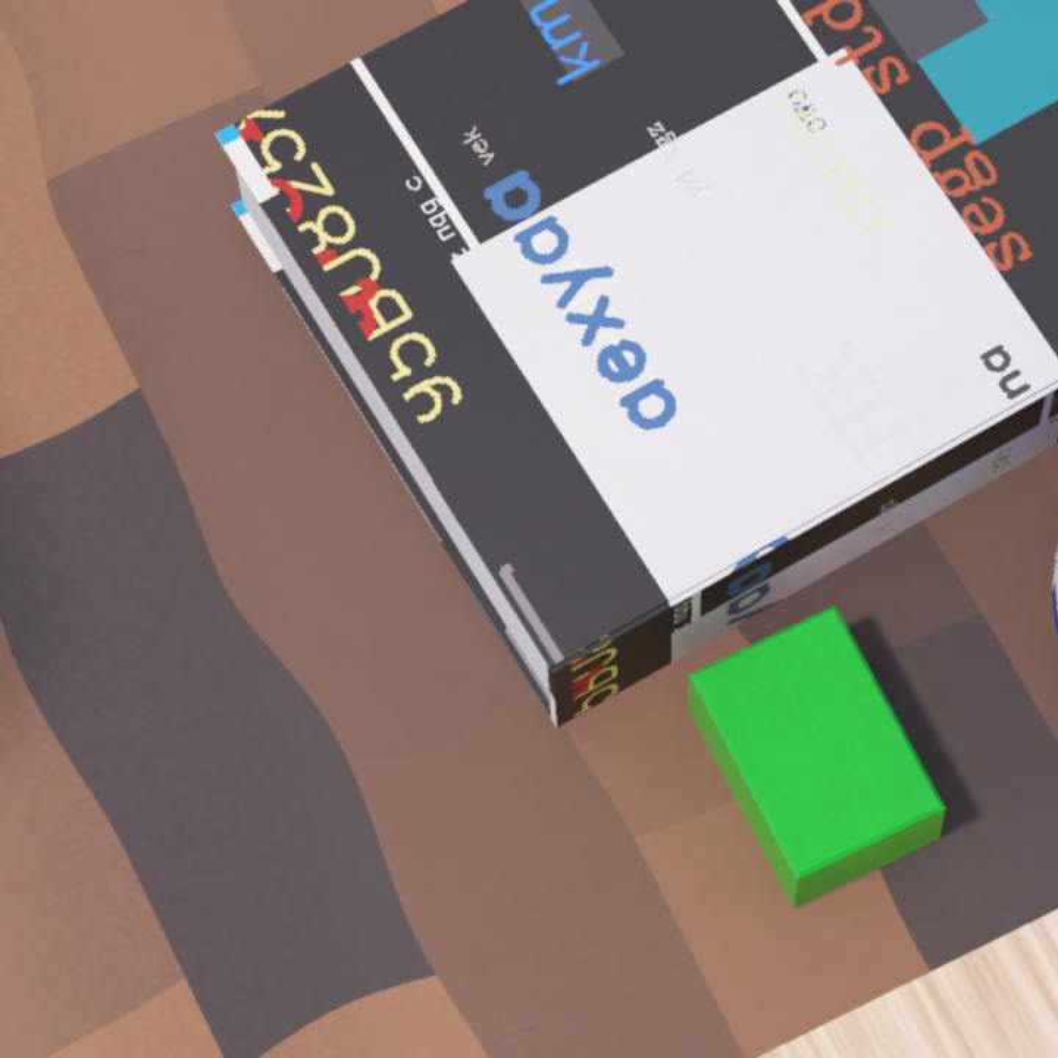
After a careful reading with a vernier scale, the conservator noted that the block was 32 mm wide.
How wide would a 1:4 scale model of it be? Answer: That comes to 8 mm.
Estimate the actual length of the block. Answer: 46 mm end to end.
